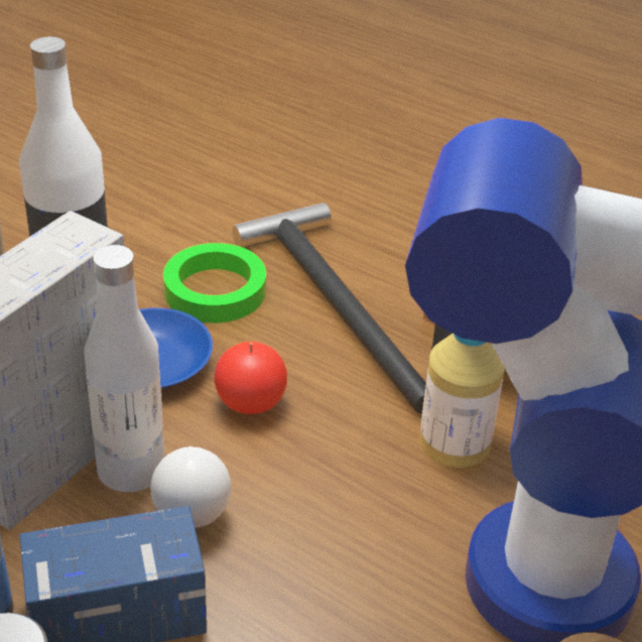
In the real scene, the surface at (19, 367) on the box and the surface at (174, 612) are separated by 222 mm, point to point.
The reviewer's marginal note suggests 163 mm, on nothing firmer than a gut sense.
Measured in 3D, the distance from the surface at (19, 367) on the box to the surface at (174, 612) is 222 mm.
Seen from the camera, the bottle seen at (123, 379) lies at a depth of 950 mm.
